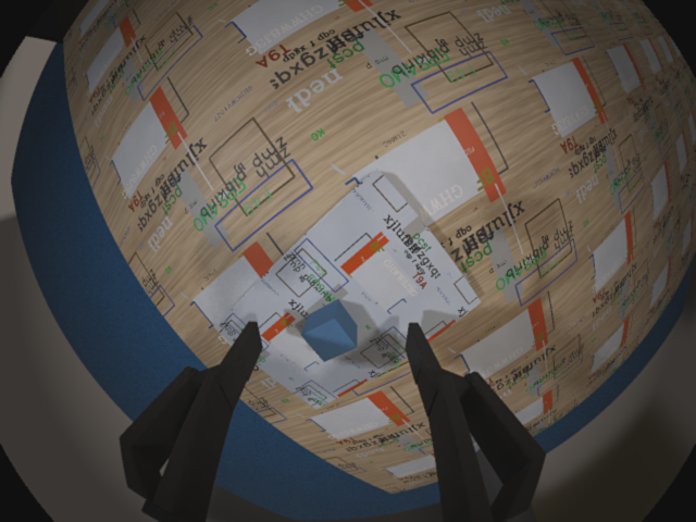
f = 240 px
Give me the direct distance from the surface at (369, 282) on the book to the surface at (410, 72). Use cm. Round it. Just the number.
15
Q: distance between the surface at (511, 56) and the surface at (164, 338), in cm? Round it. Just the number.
215
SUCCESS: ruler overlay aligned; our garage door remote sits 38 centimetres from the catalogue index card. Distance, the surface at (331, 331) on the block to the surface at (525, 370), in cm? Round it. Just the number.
24
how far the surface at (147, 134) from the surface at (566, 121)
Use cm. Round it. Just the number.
38
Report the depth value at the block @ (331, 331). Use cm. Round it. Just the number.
14
